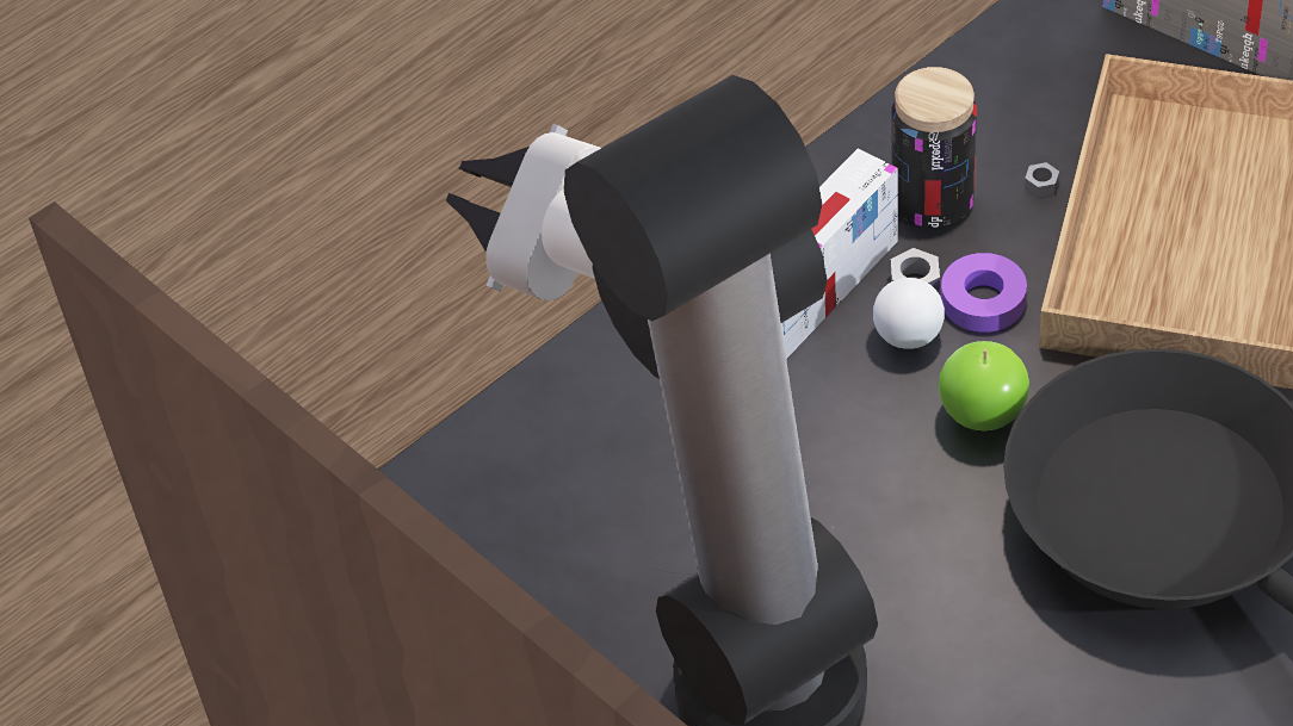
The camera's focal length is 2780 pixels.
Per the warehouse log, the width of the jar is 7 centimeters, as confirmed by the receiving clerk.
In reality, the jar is 7 centimeters wide.
